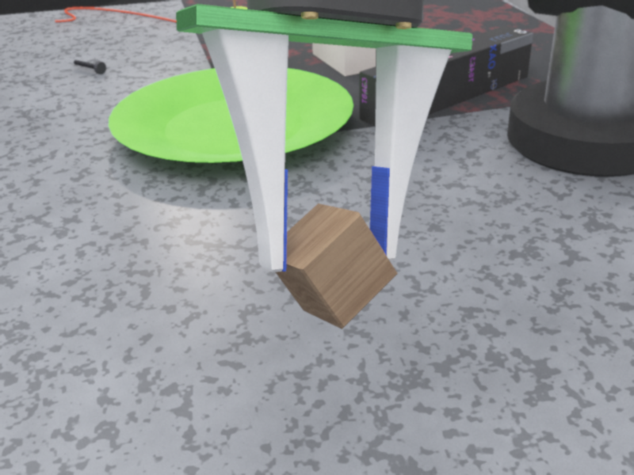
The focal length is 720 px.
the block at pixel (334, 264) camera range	23 centimetres
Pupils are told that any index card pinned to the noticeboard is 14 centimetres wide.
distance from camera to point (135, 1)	456 centimetres
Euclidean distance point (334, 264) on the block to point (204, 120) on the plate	48 centimetres
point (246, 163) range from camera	22 centimetres
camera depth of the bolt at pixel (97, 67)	79 centimetres
